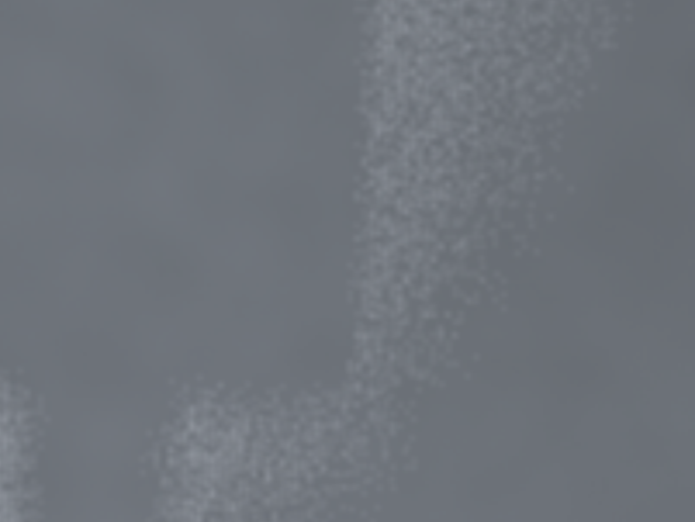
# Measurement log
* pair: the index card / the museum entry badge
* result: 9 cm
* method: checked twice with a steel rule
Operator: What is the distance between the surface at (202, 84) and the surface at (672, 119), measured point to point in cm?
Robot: 5 cm
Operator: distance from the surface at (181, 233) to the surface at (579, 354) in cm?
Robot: 5 cm
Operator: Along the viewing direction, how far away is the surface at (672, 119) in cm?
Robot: 9 cm
